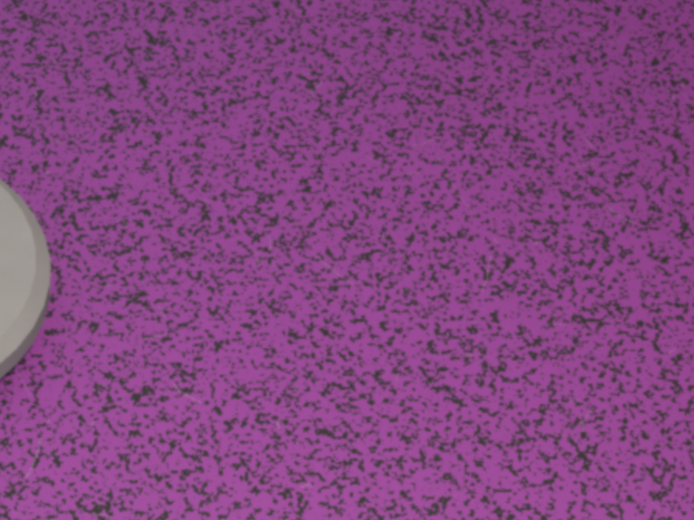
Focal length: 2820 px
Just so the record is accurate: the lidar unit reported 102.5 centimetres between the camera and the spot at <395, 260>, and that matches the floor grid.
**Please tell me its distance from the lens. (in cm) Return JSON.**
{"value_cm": 102.5}

